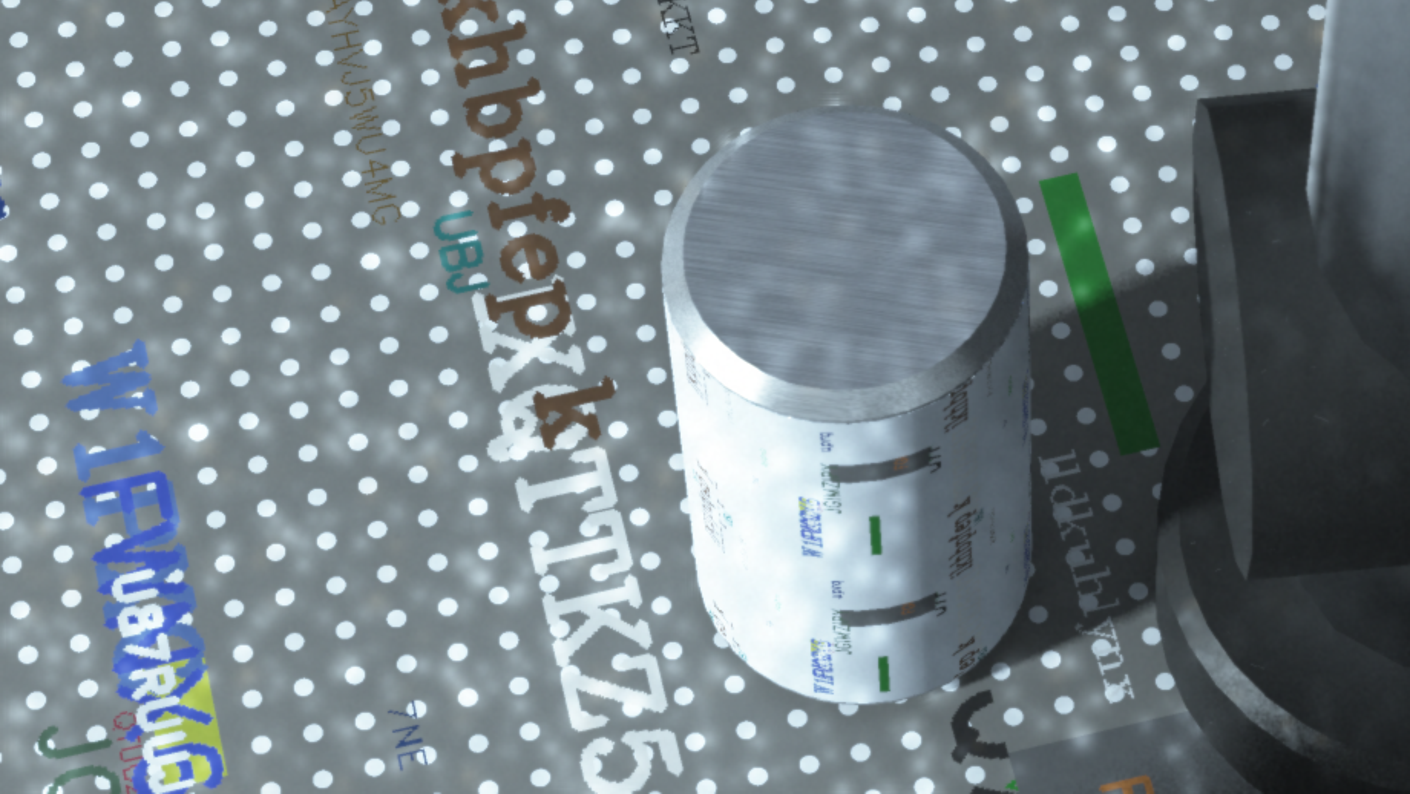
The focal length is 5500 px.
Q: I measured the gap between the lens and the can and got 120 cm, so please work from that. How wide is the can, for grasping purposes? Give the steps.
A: Distance from the camera: about 120.0 cm (your figure)
Endpoints: (679, 424), (1028, 385)
Size in the image = sqrt((1028 - 679)^2 + (424 - 385)^2) = 351 px
Real size = distance from the camera * size in the image / focal length = 120.0 * 351 / 5500 = 7.7 cm
